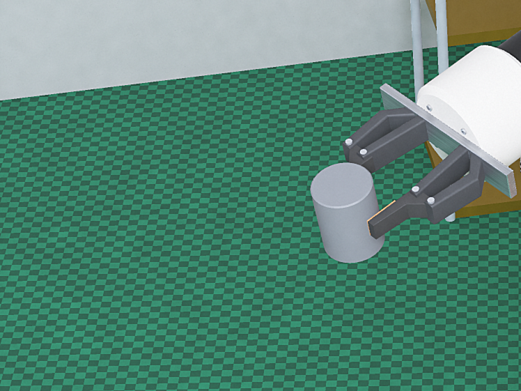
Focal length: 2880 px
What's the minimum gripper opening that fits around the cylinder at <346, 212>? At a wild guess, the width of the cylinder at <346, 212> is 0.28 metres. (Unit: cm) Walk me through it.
Depth ≈ 185.2 cm
Endpoints: (318, 219), (377, 205)
Apparent size = √((377 - 318)² + (219 - 205)²) = 61 px
Real size = depth × apparent size / focal length = 185.2 × 61 / 2880 = 3.9 cm
